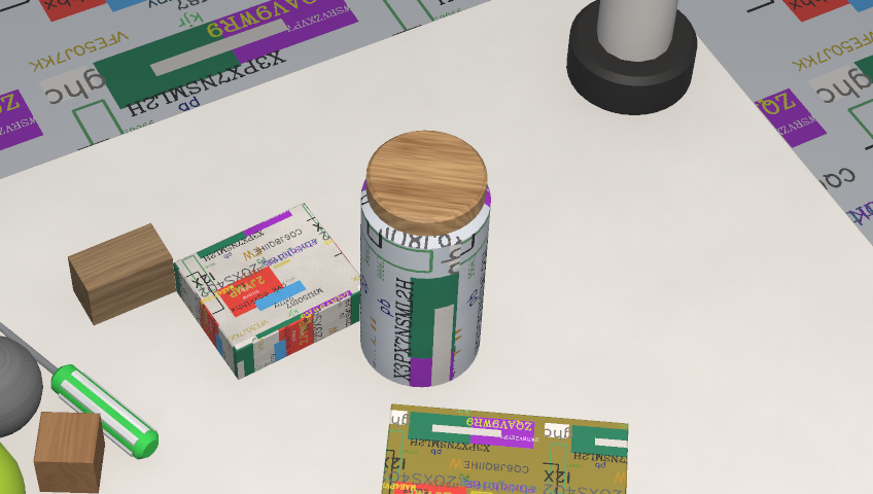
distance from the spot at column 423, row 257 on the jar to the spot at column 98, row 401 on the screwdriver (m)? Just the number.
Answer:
0.207
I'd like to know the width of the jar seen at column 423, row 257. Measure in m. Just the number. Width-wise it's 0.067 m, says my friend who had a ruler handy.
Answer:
0.067
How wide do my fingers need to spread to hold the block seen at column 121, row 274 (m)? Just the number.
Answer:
0.058
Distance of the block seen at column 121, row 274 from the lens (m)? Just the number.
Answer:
1.218
